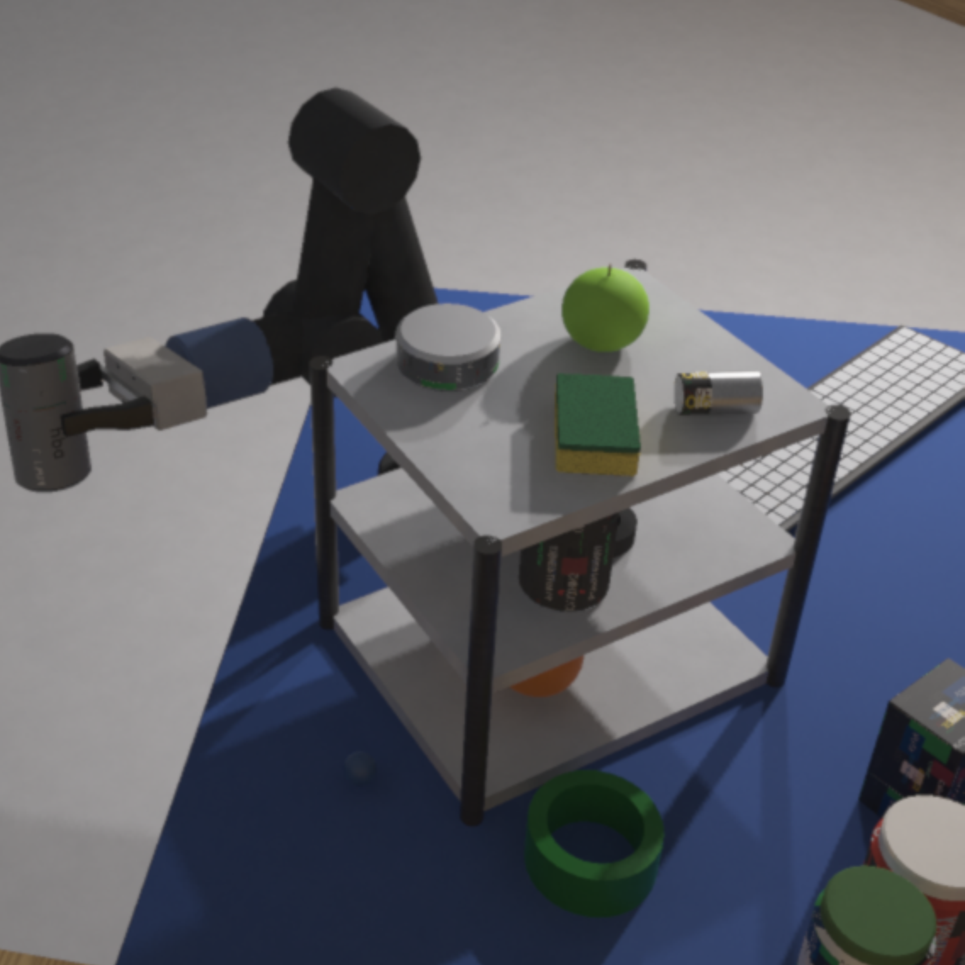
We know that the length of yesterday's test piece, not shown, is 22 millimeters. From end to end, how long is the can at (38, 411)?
Around 133 millimeters

